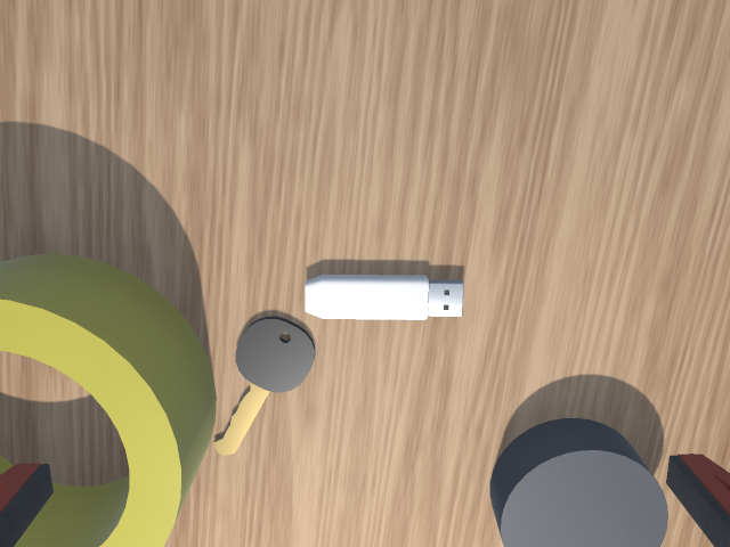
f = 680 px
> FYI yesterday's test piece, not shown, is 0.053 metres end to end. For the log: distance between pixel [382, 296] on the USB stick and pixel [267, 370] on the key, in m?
About 0.05 metres apart.
